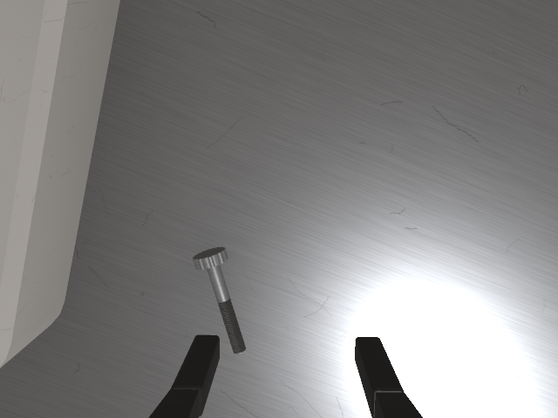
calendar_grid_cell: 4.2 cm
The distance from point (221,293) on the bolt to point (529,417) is 12.9 cm.
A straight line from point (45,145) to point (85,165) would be 3 cm long.
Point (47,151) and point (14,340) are 5.9 cm apart.
